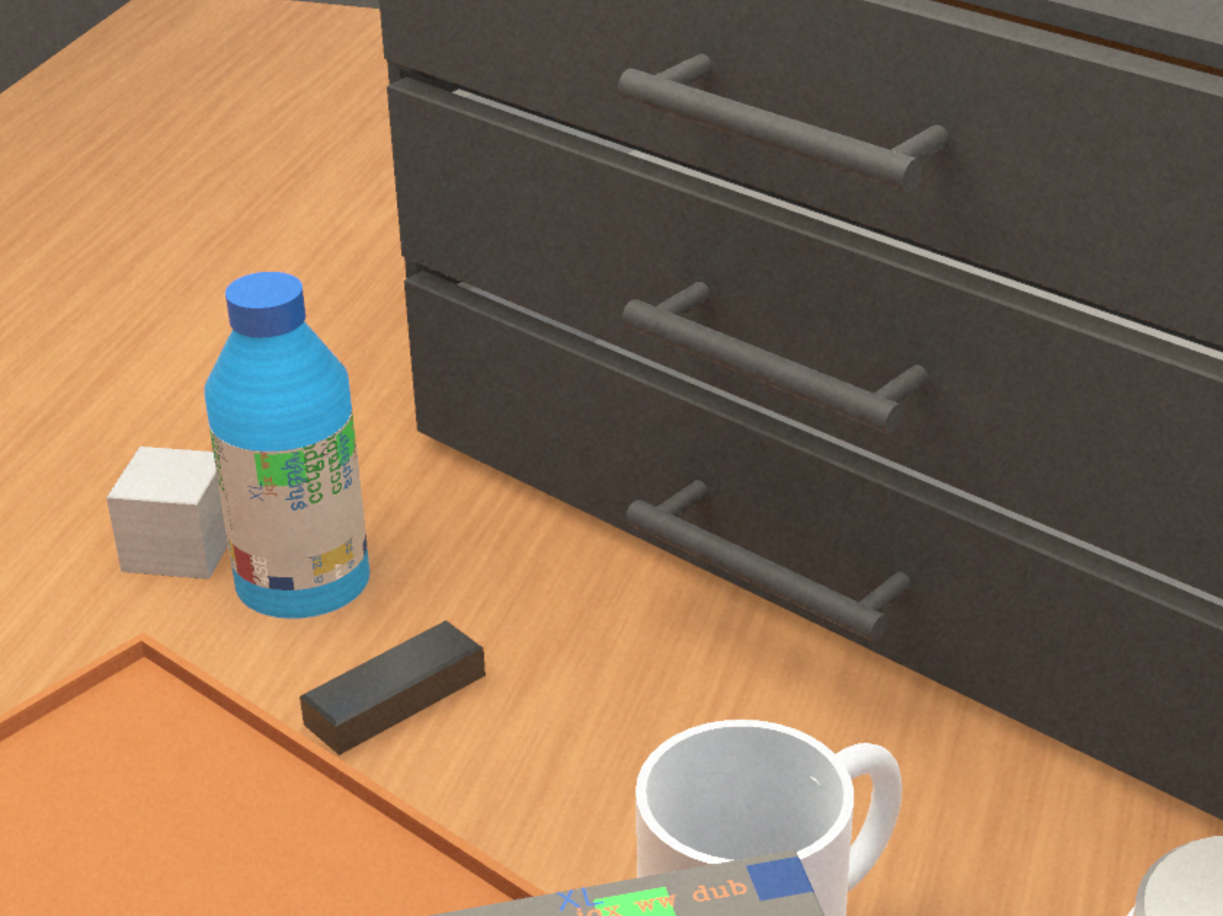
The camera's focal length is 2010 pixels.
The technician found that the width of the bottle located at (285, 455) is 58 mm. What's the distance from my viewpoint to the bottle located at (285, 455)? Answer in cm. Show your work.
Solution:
True size = 5.8 cm (your figure)
Endpoints: (215, 455), (354, 434)
Size in the image = √((354 − 215)² + (455 − 434)²) = 141 px
Distance from the camera = focal length × true size / size in the image = 2010 × 5.8 / 141 = 82.7 cm
